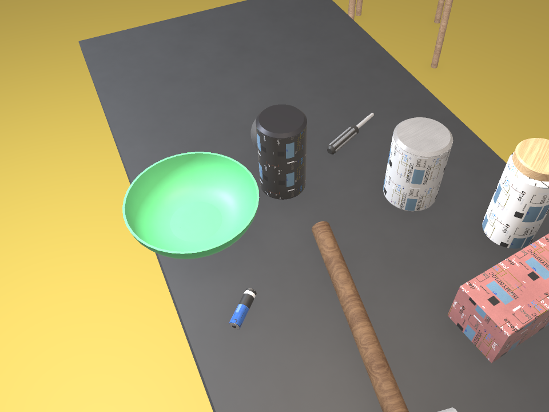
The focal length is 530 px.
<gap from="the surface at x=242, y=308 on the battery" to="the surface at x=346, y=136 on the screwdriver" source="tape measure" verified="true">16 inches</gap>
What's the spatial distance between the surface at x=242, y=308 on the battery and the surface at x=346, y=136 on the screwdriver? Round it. 16 inches
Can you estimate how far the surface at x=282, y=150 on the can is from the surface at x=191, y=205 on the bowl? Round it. 8 inches
